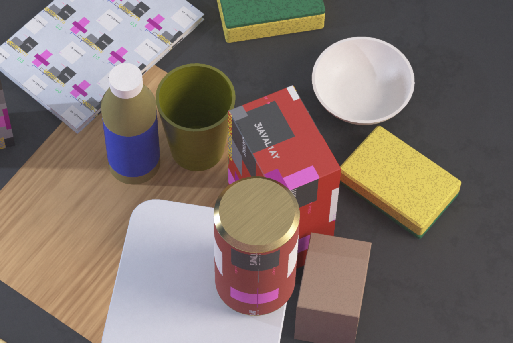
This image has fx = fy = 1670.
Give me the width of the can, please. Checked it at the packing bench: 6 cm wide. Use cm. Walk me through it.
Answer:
Actual span ≈ 6.0 cm (from the question)
Answer: 6.0 cm
